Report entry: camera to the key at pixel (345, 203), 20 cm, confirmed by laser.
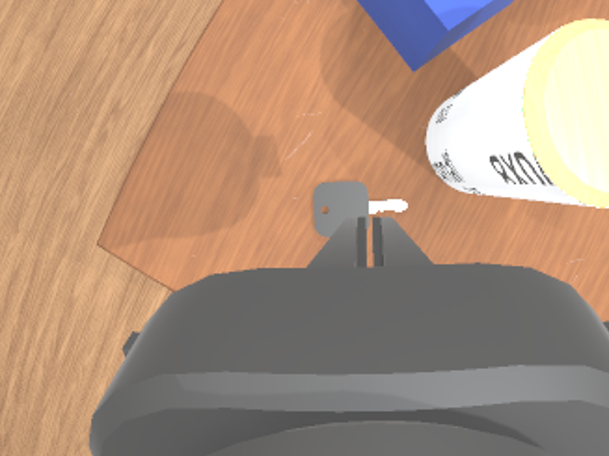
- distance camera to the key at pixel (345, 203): 20 cm
